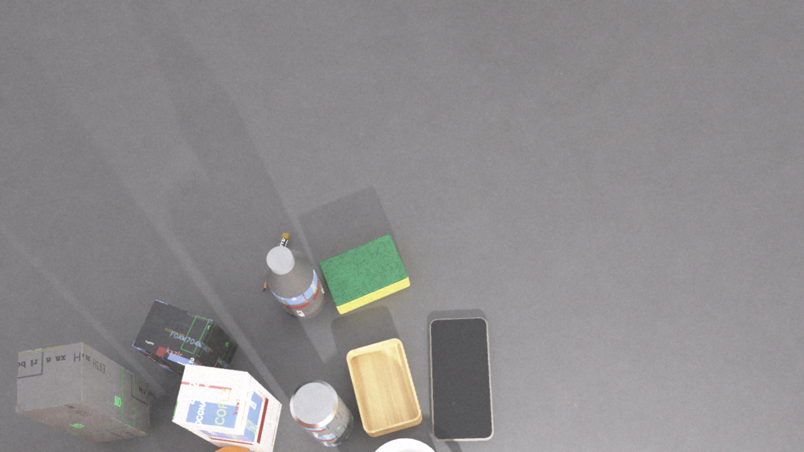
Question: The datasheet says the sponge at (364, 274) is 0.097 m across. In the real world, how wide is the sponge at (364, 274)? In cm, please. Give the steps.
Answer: True span = 9.7 cm (given)
There's nothing to calculate: the width is 9.7 cm.
